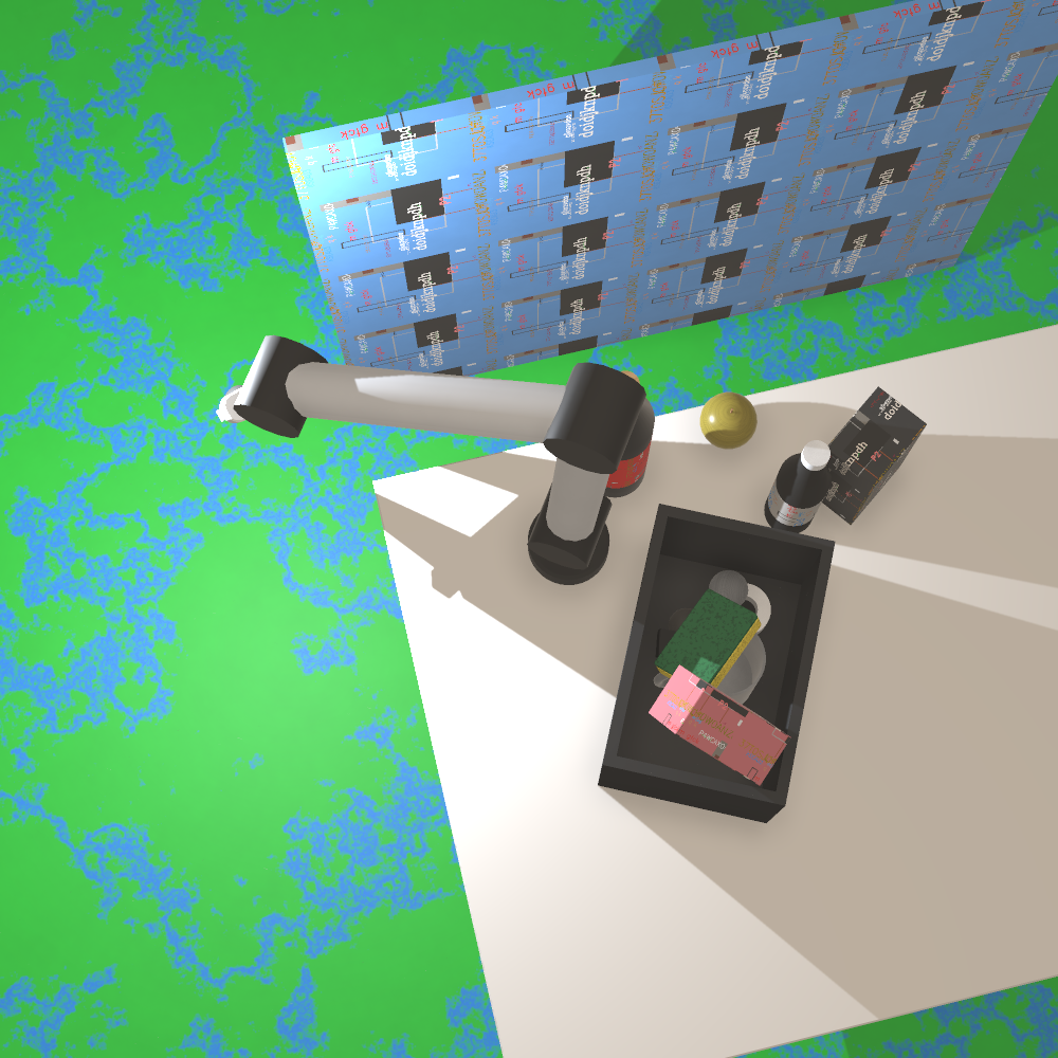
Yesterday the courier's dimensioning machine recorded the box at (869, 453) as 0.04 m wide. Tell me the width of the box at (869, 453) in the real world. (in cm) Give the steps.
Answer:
Real size = 4.0 cm (given)
Answer: 4.0 cm
